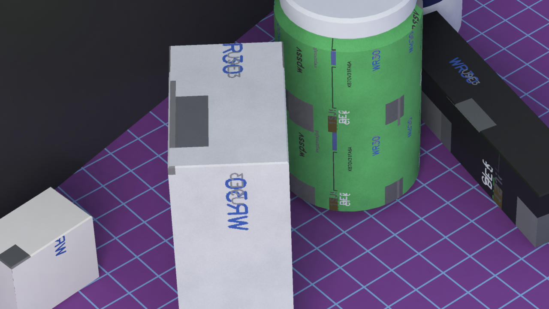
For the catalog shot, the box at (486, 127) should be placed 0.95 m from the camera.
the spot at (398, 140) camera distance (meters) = 1.31
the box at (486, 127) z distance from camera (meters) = 1.34
